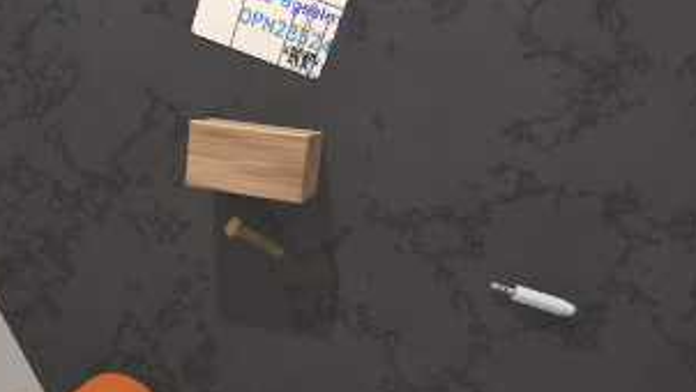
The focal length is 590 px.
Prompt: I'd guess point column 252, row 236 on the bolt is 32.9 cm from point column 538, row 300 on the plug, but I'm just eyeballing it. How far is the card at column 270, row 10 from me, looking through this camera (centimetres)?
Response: Roughly 36.6 cm.

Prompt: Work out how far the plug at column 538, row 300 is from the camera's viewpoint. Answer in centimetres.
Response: Approximately 36.1 cm.

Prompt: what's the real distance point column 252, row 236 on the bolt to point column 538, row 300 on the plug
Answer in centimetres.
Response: approx 17.6 cm

